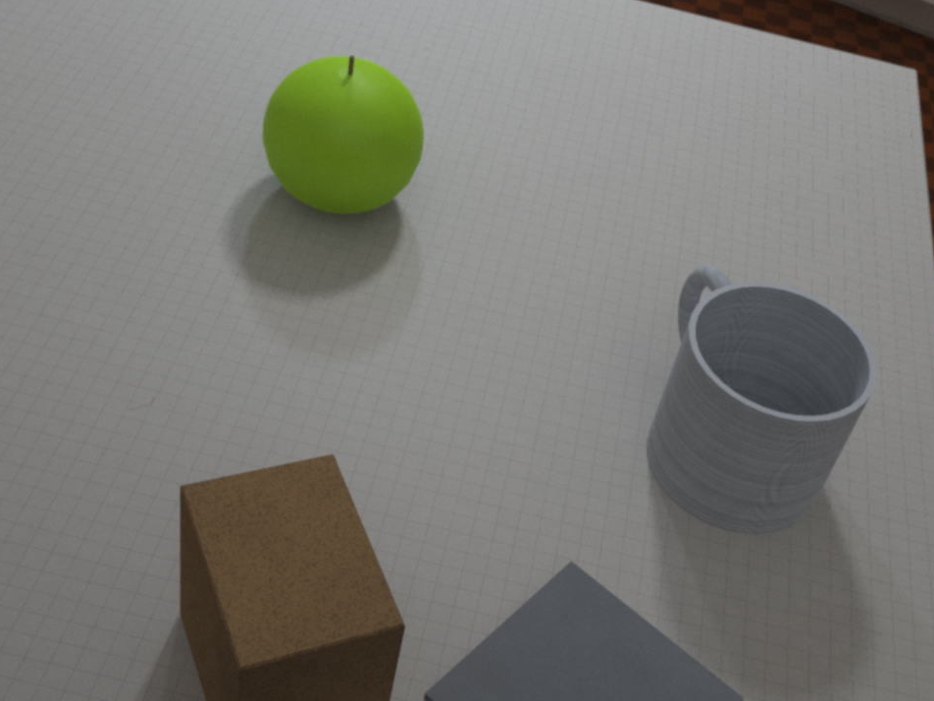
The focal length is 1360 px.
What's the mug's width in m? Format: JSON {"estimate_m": 0.083}
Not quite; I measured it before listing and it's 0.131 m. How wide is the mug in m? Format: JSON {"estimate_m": 0.131}
